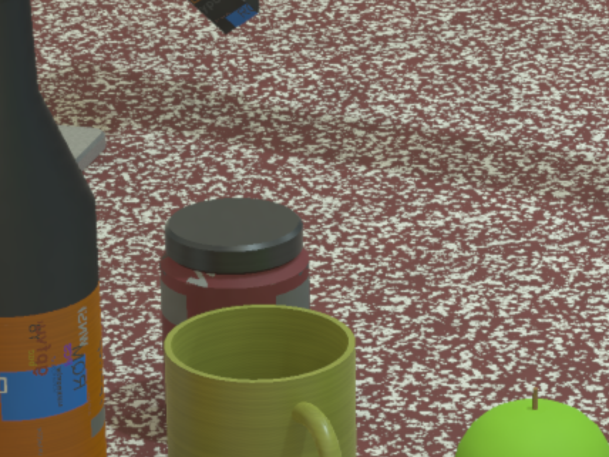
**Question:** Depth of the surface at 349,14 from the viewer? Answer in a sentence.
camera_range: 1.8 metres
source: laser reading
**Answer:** Relative to the camera, the surface at 349,14 sits at a depth of 1.8 metres.

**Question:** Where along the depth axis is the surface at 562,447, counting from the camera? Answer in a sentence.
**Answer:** The z-distance from the camera to the surface at 562,447 is 1.16 metres.

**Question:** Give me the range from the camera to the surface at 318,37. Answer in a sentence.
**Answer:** The camera sees the surface at 318,37 at a depth of 1.76 metres.

